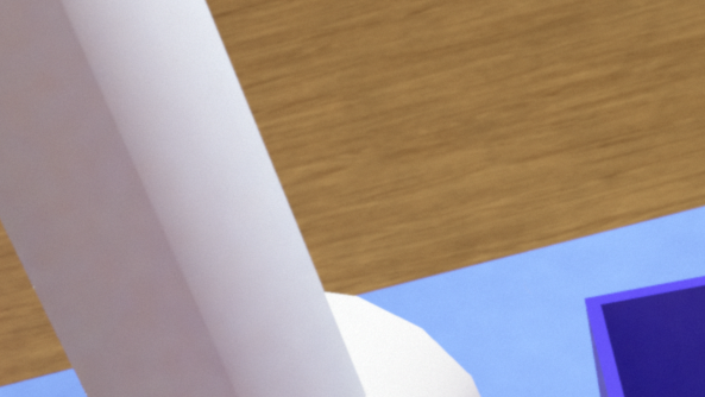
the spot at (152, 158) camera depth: 0.669m
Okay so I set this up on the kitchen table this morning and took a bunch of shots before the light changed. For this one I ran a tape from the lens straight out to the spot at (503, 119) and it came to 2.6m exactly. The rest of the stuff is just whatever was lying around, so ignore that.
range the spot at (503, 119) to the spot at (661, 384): 1.811m
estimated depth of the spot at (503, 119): 2.6m
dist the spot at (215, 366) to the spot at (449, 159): 1.891m
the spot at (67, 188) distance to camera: 0.642m
